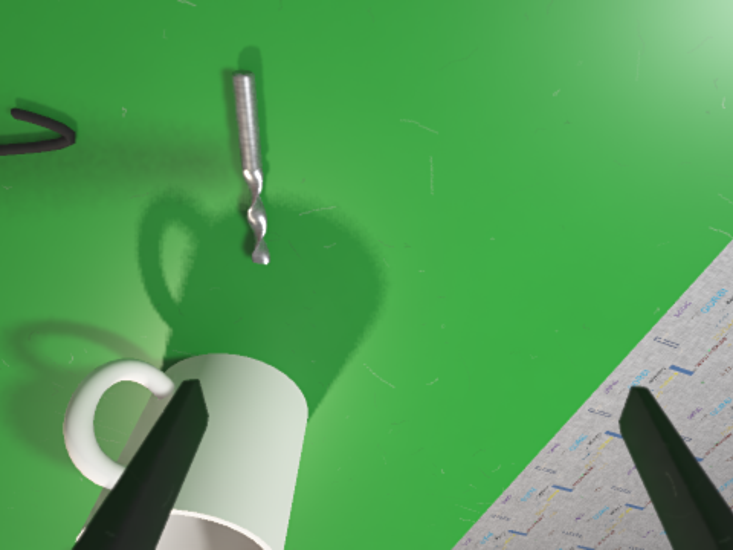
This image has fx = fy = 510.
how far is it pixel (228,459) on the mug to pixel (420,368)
Approx. 10.4 cm.
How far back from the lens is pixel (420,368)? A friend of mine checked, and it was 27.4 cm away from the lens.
27.4 cm.
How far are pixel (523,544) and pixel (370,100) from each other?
Approx. 223.6 cm.
